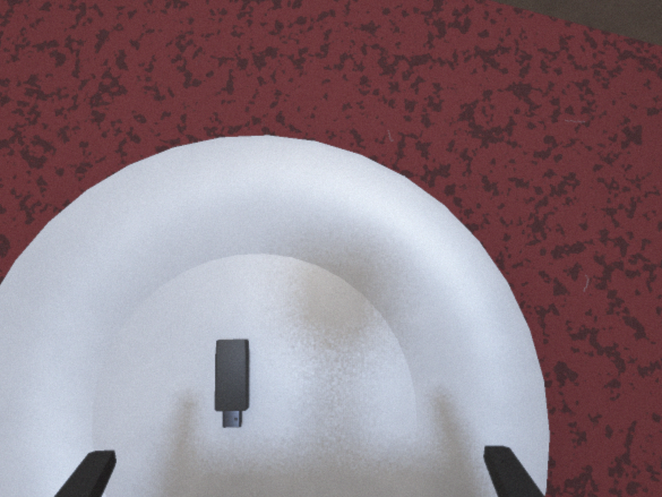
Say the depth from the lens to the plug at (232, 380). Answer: Approximately 216 millimeters.
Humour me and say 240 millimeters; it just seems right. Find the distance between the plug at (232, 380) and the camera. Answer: Approximately 216 millimeters.
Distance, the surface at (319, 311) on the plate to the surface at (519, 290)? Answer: Approximately 91 millimeters.
